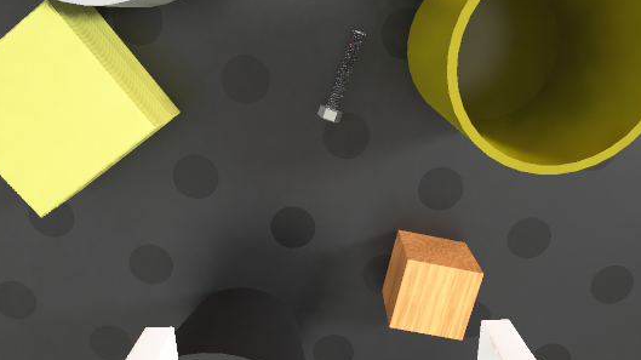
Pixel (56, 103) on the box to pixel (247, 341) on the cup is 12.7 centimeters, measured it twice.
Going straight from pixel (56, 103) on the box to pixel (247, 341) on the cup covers 12.7 centimeters.
